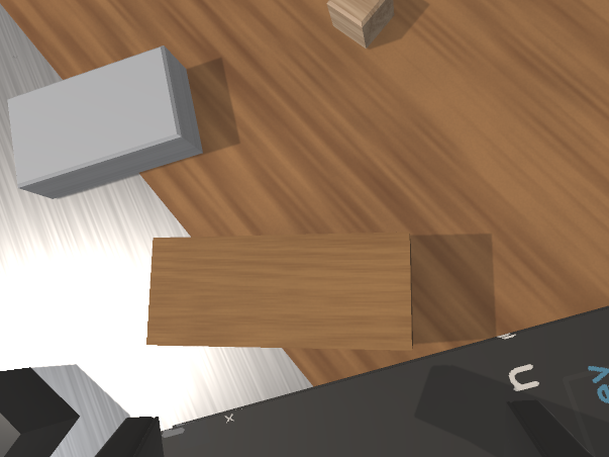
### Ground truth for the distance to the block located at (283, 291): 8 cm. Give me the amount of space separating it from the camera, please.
No need to estimate: it's 8 cm.

